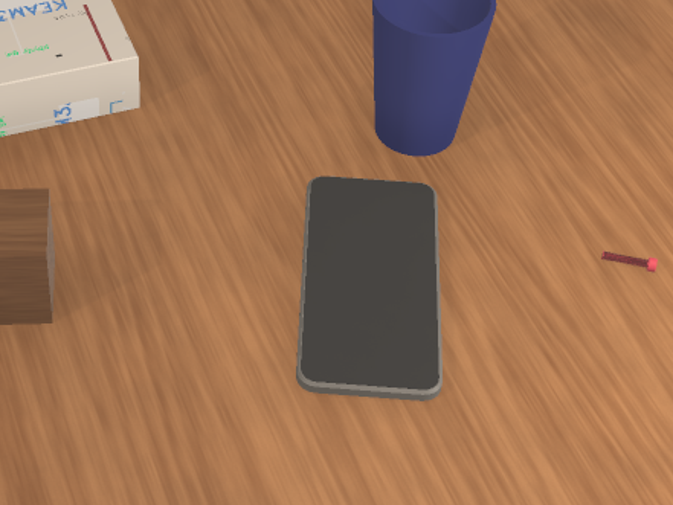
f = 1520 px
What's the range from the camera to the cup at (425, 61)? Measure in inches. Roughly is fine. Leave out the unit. 33
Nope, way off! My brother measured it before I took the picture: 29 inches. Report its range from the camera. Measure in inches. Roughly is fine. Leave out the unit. 29
